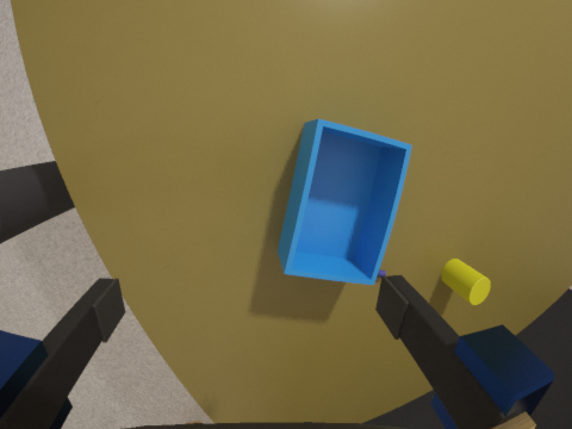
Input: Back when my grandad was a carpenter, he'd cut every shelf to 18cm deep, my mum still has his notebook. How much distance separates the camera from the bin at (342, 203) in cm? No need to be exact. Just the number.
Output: 28
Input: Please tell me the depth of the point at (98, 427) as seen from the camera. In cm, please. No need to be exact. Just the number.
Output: 144
